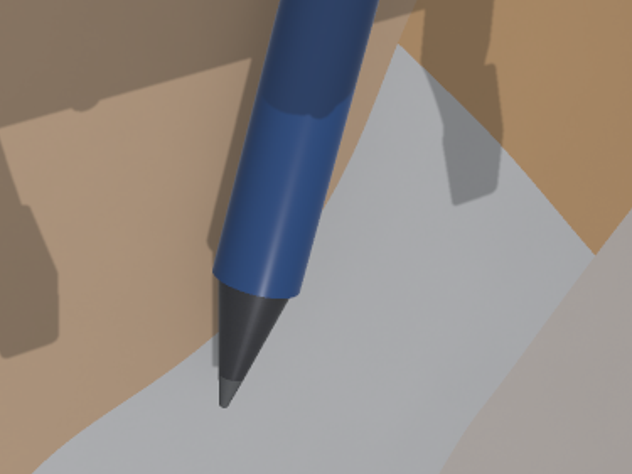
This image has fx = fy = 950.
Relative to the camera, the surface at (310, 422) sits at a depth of 18.5 centimeters.
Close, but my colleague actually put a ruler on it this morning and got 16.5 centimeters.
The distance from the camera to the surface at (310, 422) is 16.5 centimeters.
